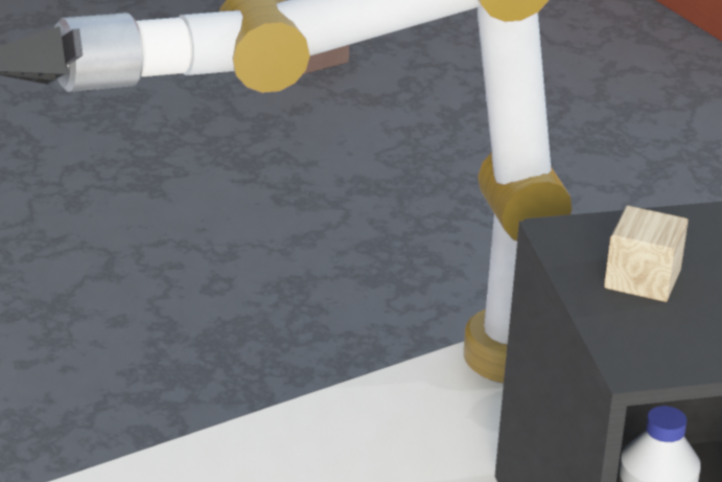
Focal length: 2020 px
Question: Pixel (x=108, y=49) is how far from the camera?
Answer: Its depth is about 1.62 meters.

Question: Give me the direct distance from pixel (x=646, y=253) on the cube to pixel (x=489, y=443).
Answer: The distance is about 0.35 meters.

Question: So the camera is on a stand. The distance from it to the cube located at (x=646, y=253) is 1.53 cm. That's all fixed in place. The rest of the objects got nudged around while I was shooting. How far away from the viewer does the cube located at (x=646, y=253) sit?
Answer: 1.53 cm can't be right. It looks like about 1.53 meters.

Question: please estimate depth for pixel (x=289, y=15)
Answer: Pixel (x=289, y=15) sits about 1.68 meters away.

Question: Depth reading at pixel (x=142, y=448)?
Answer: The camera is 2.84 meters from pixel (x=142, y=448).

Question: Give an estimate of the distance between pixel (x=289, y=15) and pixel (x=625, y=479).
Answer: Looks like 0.47 meters.

